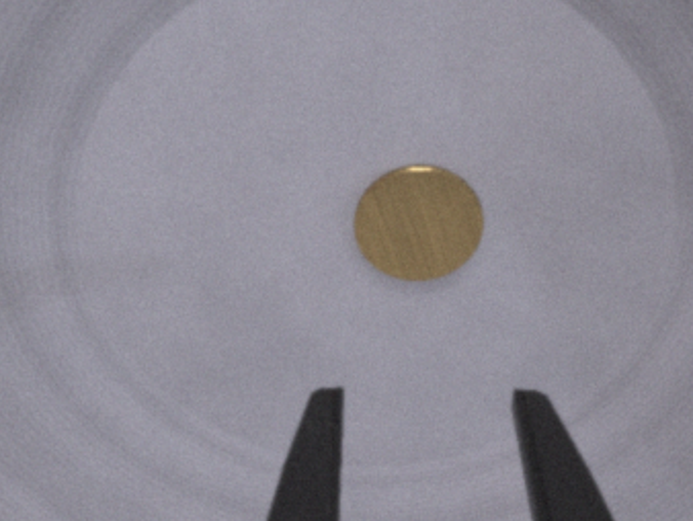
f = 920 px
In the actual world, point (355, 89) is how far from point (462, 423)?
about 0.083 metres

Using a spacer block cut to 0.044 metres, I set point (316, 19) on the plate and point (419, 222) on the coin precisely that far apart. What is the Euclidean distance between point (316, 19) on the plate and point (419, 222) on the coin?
0.044 metres

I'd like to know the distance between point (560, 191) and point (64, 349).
about 0.108 metres

